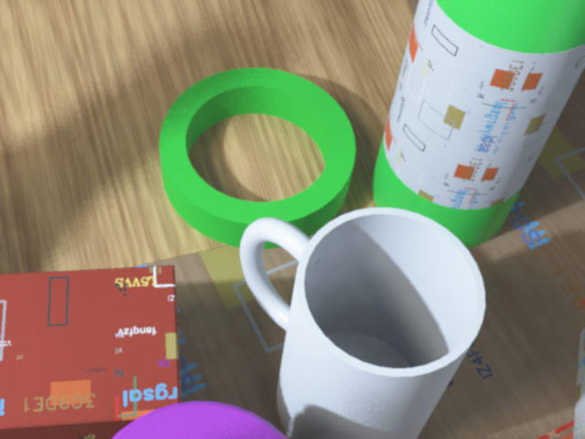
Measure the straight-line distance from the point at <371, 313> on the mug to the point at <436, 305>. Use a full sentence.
Going straight from the point at <371, 313> on the mug to the point at <436, 305> covers 47 millimeters.
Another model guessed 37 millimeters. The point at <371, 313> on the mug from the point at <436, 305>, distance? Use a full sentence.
Between the point at <371, 313> on the mug and the point at <436, 305>, the distance is 47 millimeters.
